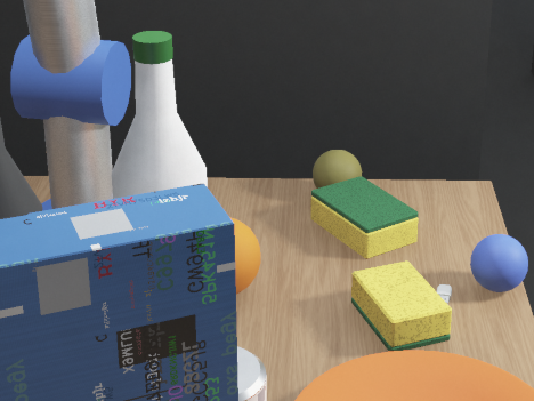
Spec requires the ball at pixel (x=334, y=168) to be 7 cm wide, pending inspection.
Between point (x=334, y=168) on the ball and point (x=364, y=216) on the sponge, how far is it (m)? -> 0.101 m
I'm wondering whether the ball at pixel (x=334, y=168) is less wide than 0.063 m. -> Yes
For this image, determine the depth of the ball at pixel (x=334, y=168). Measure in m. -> 1.233 m
